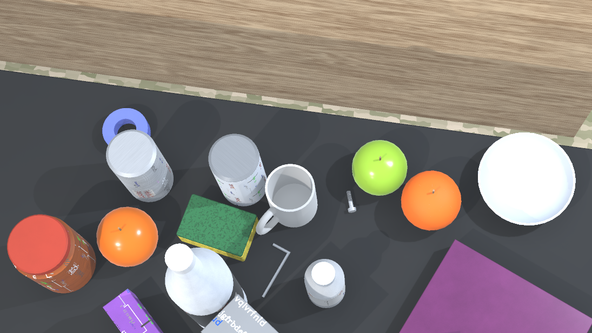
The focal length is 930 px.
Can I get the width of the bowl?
roughly 13.3 centimetres
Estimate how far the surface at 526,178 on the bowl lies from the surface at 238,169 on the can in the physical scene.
roughly 41.1 centimetres
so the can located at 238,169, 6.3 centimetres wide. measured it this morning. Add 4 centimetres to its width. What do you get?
10.3 centimetres
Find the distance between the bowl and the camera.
roughly 131.8 centimetres
